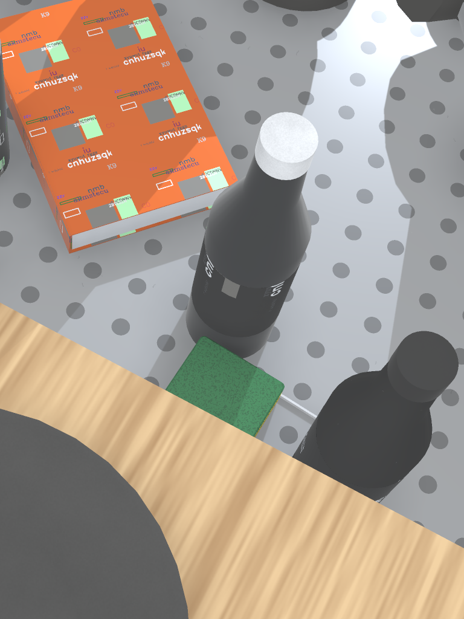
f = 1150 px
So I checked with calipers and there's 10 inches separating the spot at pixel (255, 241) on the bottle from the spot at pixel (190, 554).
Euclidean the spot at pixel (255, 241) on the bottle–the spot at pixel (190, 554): 10 inches
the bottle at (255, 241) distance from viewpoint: 25 inches
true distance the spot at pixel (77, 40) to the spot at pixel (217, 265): 10 inches
